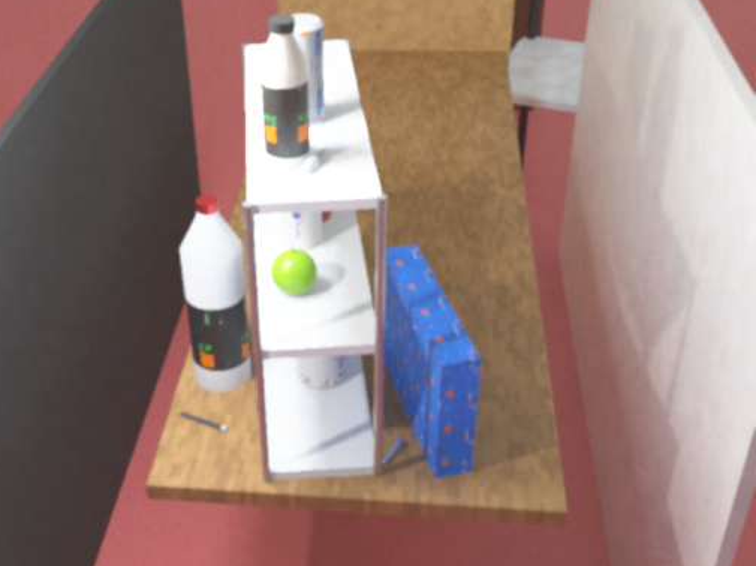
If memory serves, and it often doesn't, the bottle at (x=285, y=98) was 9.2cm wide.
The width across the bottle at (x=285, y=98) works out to 5.3cm.
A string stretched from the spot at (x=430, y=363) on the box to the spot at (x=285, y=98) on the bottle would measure 40.5cm.
